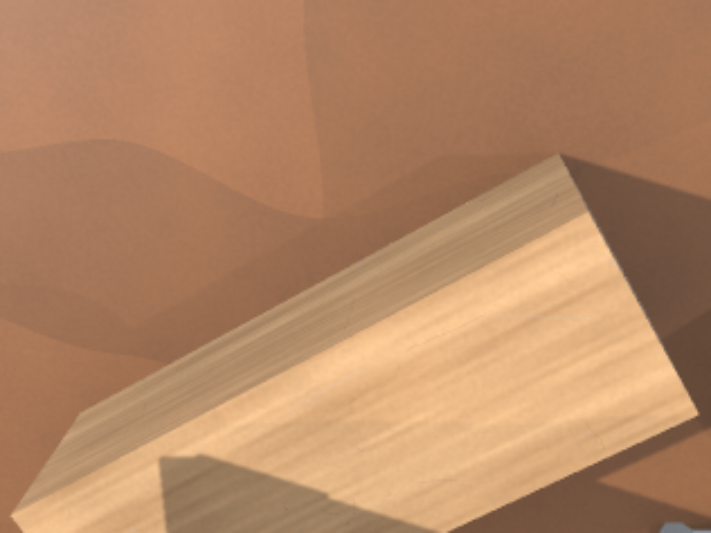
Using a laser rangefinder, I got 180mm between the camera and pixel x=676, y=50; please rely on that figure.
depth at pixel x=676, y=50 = 180mm.
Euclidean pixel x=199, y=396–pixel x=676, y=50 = 103mm.
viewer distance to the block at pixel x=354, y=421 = 166mm.
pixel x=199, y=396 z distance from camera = 177mm.
